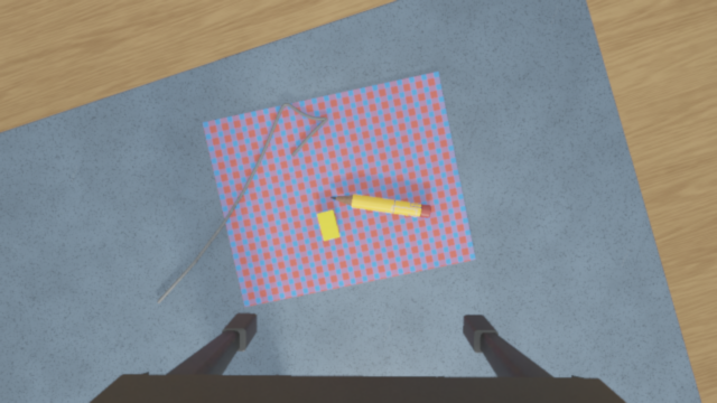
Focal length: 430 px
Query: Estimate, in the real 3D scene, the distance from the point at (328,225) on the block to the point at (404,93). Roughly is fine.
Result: Approximately 7 inches.
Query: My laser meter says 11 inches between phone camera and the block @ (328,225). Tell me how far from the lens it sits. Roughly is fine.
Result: No need to estimate: it's 11 inches.
